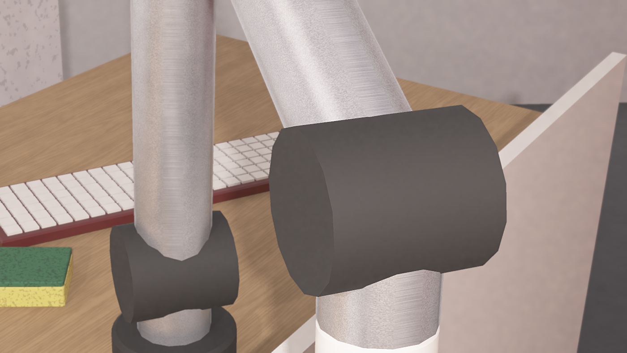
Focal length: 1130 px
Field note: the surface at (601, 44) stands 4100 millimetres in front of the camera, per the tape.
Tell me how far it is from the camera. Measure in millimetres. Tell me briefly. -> 4100 millimetres.
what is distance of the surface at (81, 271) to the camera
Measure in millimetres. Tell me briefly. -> That's 1167 millimetres.
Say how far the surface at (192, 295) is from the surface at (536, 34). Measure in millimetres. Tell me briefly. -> Straight line: 3269 millimetres.
